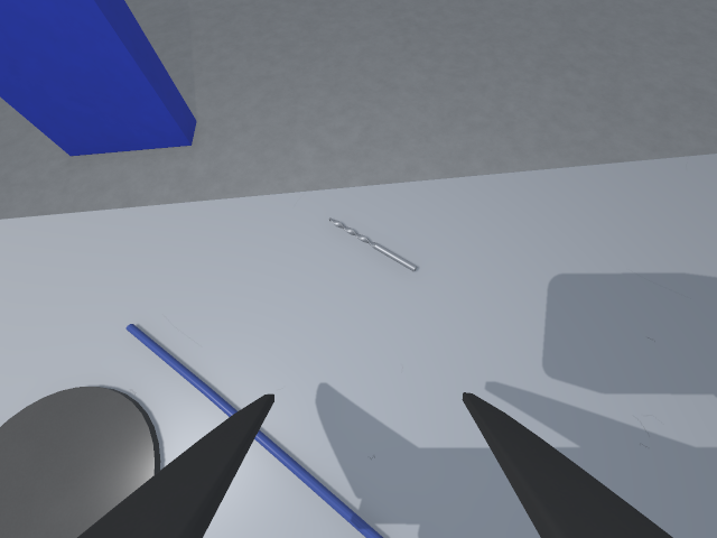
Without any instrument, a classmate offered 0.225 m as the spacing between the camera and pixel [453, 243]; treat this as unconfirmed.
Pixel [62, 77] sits 0.928 m from the camera.
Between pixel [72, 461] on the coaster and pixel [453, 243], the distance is 0.216 m.
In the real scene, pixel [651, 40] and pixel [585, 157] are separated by 0.938 m, point to point.
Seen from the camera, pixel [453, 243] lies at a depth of 0.177 m.
